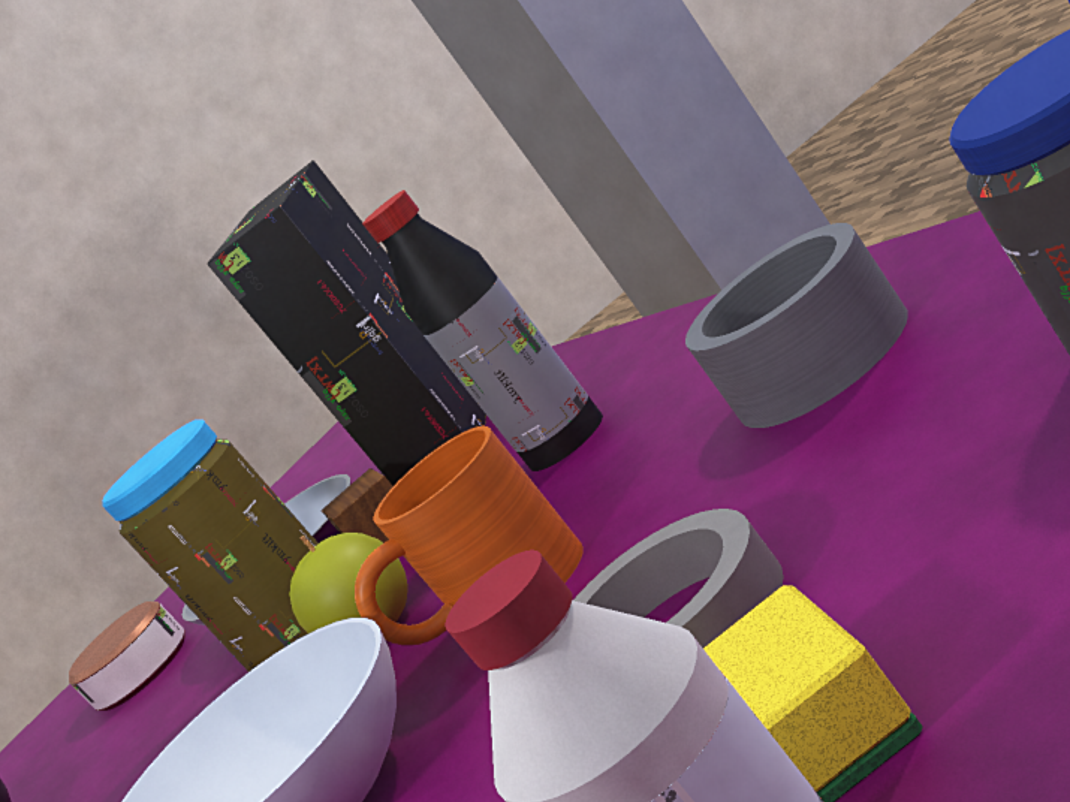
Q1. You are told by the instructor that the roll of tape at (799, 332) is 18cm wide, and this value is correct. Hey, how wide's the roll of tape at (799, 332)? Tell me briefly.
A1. 18cm

